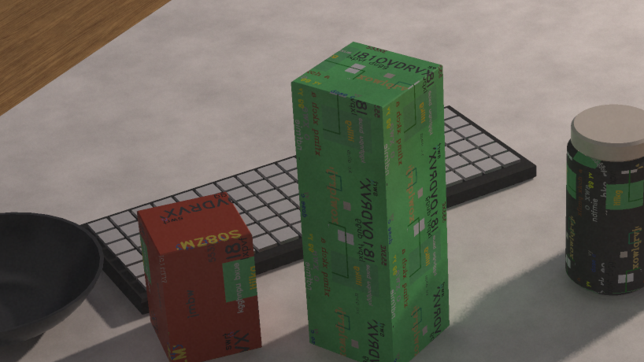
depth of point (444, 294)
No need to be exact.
I'd estimate 1.29 m.
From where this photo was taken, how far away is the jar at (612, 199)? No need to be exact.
It's about 1.28 m away.
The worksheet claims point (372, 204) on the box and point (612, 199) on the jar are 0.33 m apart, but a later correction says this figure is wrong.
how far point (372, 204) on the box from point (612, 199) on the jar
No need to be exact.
Somewhere around 0.19 m.
